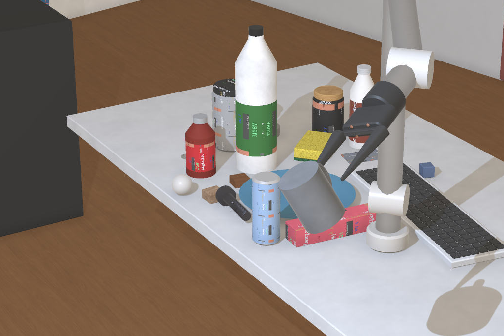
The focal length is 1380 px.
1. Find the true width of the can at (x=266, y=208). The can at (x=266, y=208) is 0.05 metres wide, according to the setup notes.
0.05 metres
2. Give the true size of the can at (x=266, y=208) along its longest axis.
0.14 metres
